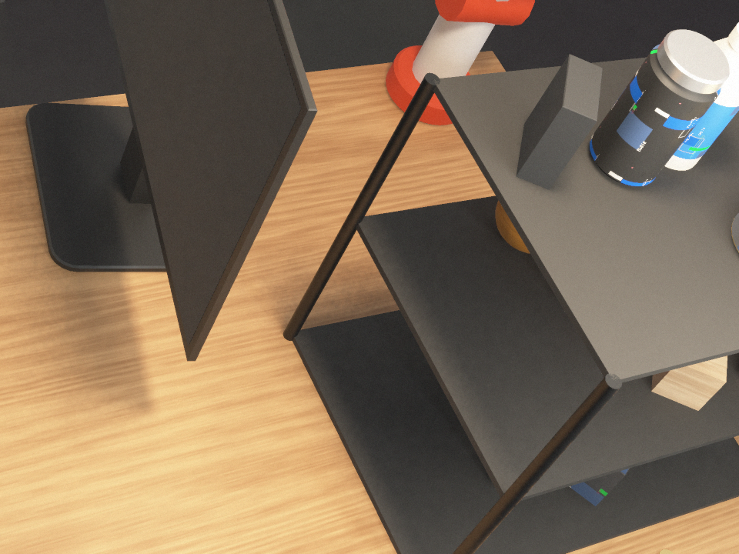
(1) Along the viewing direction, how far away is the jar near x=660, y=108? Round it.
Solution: 119 cm from the camera.
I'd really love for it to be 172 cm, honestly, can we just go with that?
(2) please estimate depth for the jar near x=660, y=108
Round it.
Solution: About 119 cm from the camera.
